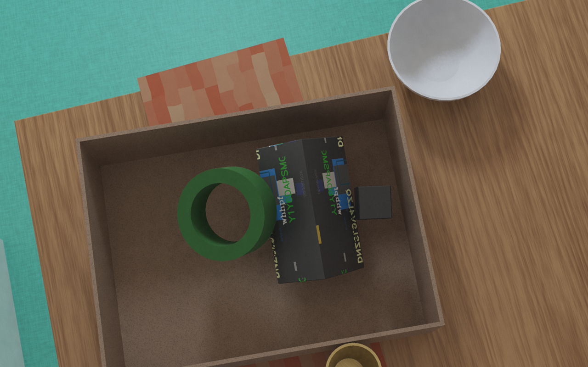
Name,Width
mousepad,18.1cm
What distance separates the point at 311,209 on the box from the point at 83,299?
approx 33.9cm
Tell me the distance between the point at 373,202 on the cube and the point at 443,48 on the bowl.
Straight line: 28.7cm.
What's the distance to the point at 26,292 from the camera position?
184.6cm.
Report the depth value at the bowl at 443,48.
Roughly 124.4cm from the viewpoint.
